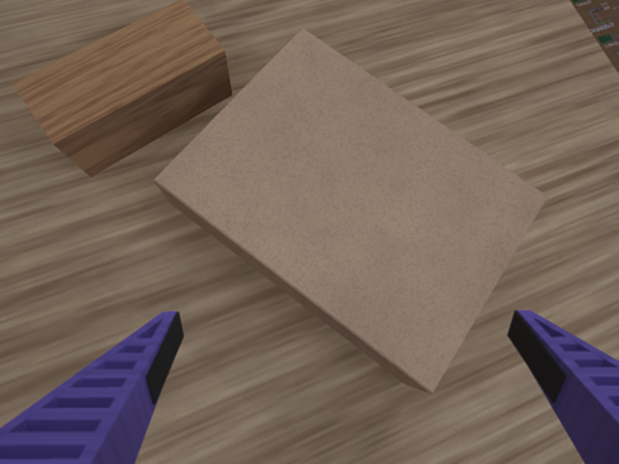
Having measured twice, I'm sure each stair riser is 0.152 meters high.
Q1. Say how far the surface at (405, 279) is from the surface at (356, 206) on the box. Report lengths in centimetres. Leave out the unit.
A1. 4

